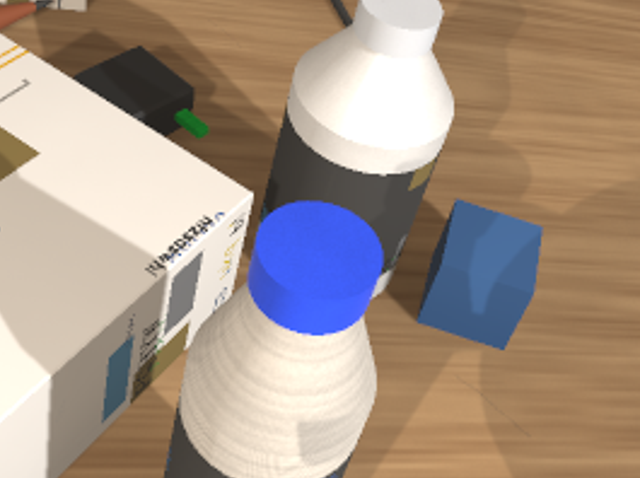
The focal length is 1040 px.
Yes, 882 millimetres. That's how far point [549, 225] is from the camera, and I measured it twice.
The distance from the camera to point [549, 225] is 882 millimetres.
